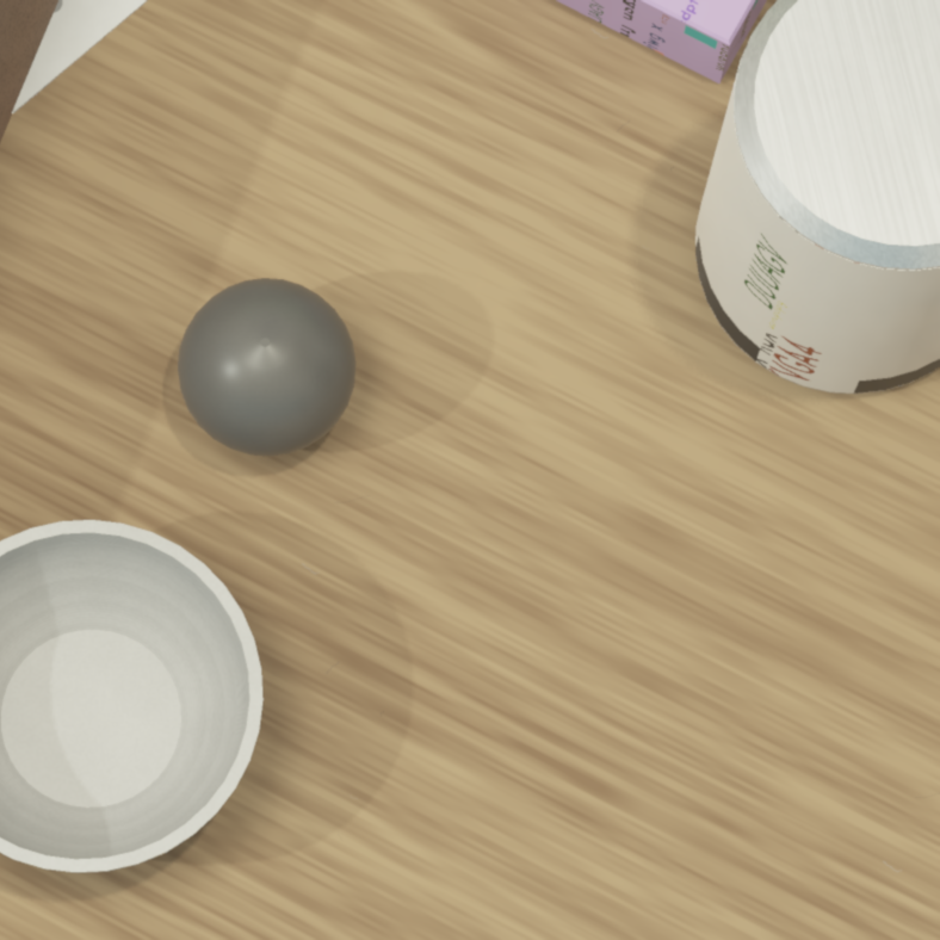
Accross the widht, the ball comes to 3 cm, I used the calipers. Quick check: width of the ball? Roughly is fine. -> 3 cm
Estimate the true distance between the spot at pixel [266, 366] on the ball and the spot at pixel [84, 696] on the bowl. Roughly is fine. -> 7 cm
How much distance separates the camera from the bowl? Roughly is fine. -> 70 cm
